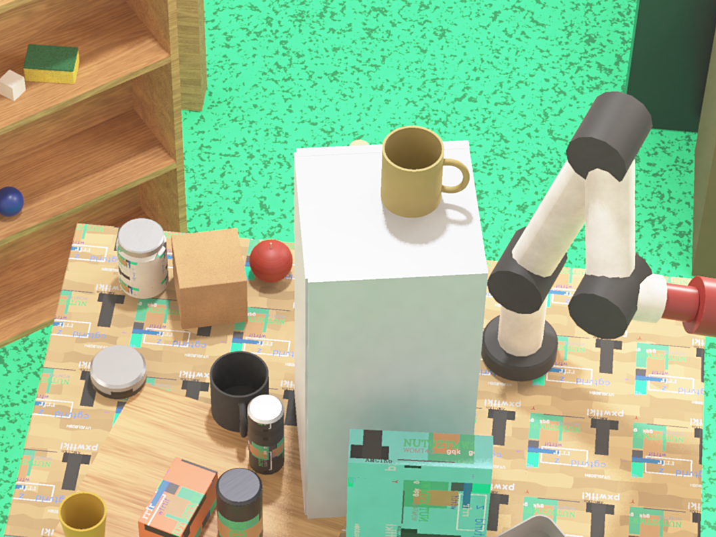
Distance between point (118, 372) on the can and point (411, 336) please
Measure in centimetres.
Estimated: 61 centimetres.
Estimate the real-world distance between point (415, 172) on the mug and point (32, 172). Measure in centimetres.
It's about 167 centimetres.
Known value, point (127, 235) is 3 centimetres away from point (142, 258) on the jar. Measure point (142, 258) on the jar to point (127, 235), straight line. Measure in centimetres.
3 centimetres
